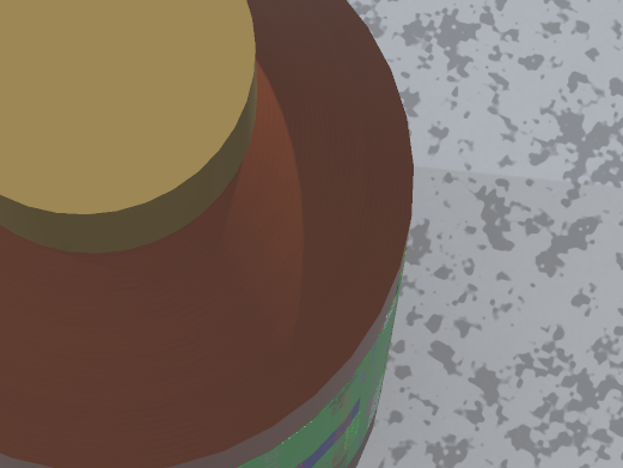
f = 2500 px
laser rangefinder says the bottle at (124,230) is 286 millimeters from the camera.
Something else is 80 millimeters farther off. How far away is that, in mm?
Going by the figure you gave, it's 366 millimeters.
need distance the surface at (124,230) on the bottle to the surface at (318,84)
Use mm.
I get 42 millimeters.
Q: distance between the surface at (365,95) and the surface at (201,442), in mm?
I get 50 millimeters.
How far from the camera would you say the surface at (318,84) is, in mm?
That's 316 millimeters.
